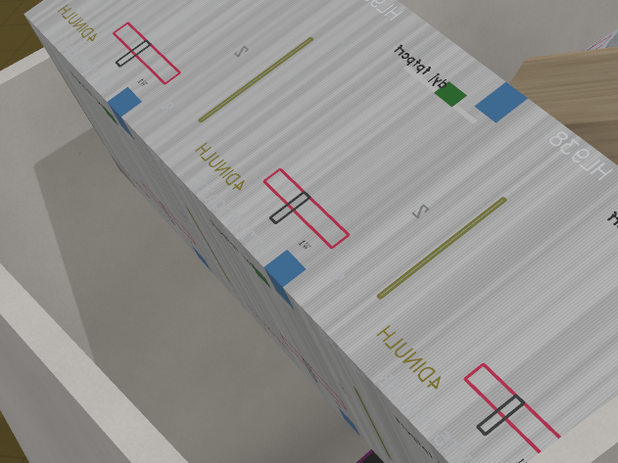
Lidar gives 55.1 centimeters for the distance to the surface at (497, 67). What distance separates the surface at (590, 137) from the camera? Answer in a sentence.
That's 38.3 centimeters.
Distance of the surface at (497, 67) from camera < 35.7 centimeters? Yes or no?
No
